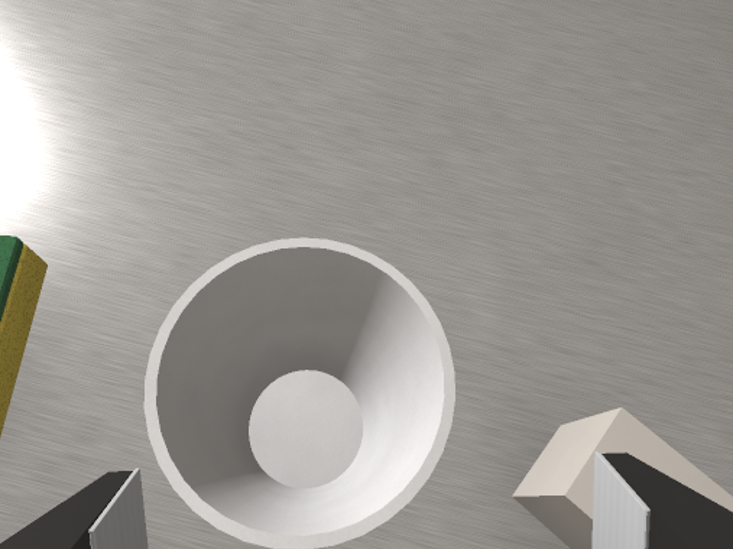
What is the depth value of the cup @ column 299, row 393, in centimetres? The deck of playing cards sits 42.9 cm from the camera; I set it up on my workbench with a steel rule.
25.2 cm
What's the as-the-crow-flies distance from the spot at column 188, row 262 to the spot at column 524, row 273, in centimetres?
17.3 cm
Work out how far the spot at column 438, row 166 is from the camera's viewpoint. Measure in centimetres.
31 cm
